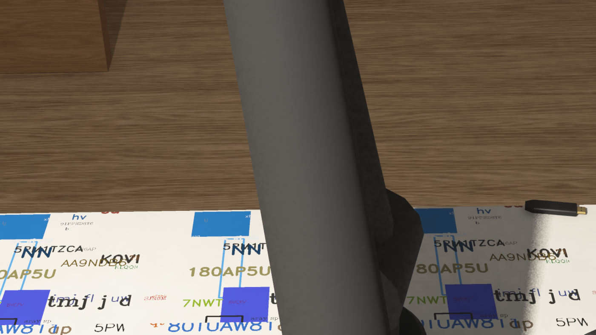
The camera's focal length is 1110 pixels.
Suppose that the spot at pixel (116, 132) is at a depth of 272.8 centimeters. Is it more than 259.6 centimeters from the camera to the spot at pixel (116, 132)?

yep

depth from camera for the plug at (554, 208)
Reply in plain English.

The range from the camera to the plug at (554, 208) is 89.4 centimeters.

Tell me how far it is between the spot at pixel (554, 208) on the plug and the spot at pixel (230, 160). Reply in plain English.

The distance from the spot at pixel (554, 208) on the plug to the spot at pixel (230, 160) is 176 centimeters.

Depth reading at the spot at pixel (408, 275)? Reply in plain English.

The camera is separated from the spot at pixel (408, 275) by 68.1 centimeters.

